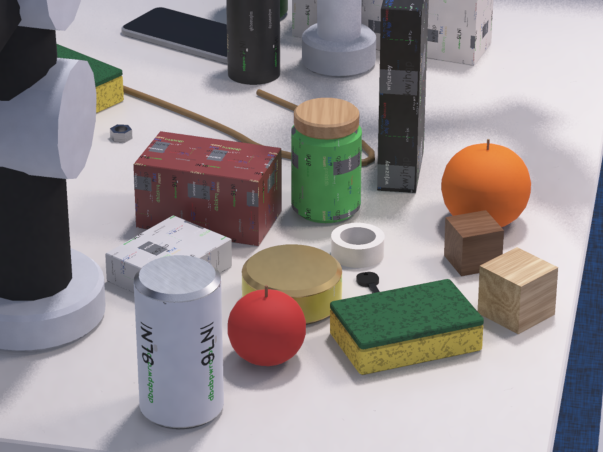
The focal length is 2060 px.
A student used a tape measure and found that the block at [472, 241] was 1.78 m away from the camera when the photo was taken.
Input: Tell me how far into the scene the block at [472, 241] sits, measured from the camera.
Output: You said it's 1.78 m.
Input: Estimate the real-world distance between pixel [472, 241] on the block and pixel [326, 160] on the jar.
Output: It comes to 0.16 m.
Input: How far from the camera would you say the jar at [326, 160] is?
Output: The camera is 1.84 m from the jar at [326, 160].
